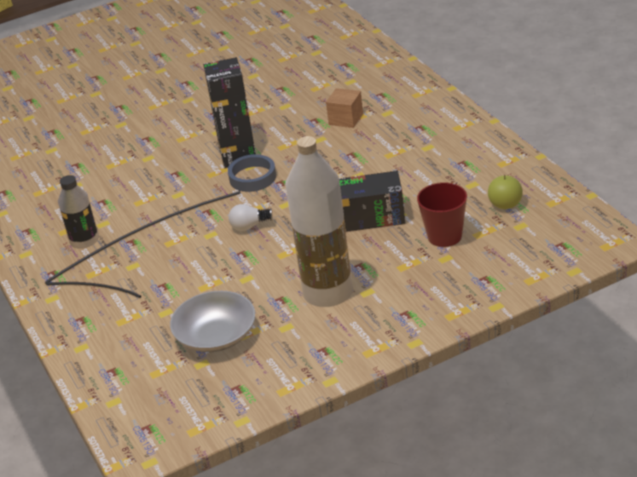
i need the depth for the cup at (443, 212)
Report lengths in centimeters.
231 cm
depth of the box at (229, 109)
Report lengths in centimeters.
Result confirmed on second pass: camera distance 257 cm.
257 cm
